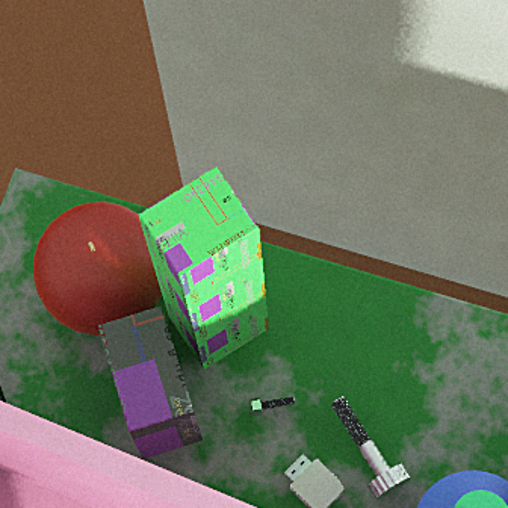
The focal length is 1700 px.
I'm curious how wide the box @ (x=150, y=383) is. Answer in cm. 3.5 cm
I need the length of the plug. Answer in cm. 3.3 cm
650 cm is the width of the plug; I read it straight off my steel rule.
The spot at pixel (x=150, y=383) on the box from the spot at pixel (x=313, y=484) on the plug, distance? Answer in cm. 12.1 cm
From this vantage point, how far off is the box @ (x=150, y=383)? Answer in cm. 93 cm
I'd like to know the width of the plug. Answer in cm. It looks closer to 2.3 cm, so I'd double-check that 650 cm.
